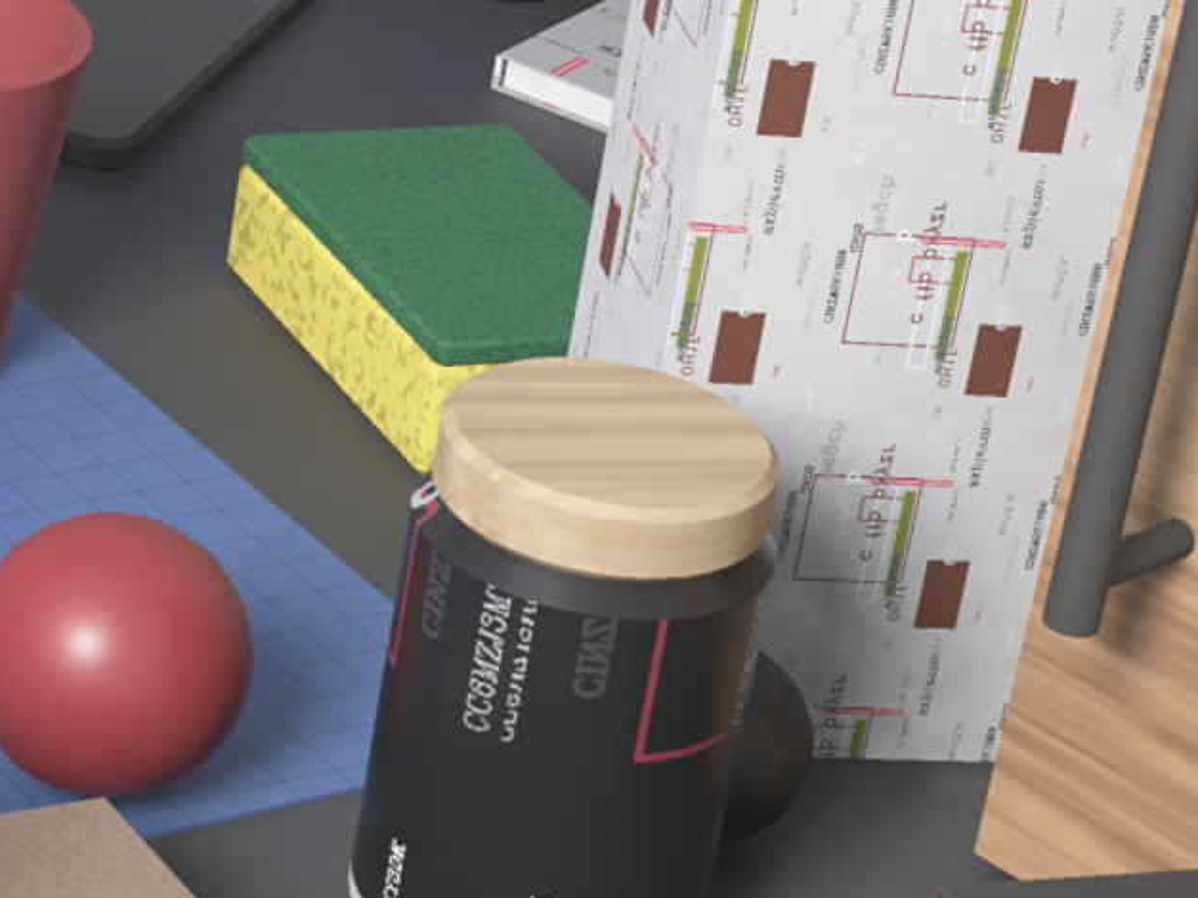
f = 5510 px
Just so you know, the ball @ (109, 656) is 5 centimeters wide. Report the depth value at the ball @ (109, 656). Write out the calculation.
Physical size = 5.0 cm (as stated)
Edge pixels: (8, 757), (210, 554)
Apparent size = √((210 - 8)² + (757 - 554)²) = 286 px
Depth = focal length × physical size / apparent size = 5510 × 5.0 / 286 = 96.3 cm
